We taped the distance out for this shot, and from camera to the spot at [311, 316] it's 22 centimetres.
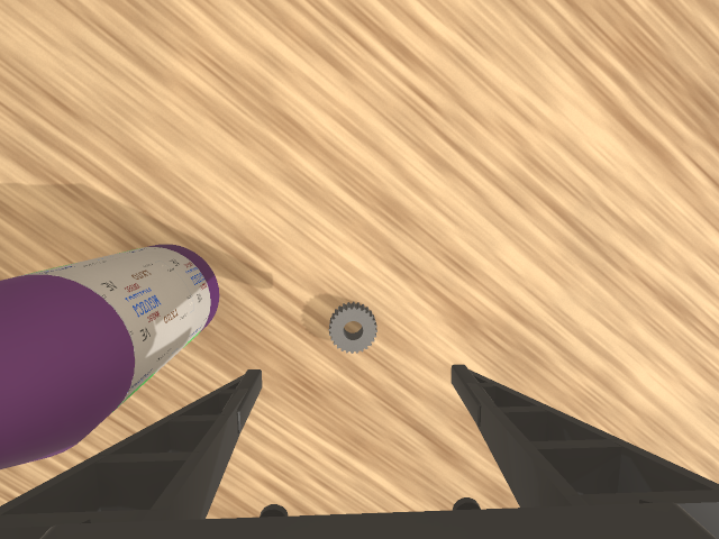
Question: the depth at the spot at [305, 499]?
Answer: 24 centimetres.

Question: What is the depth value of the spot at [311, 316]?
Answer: 22 centimetres.

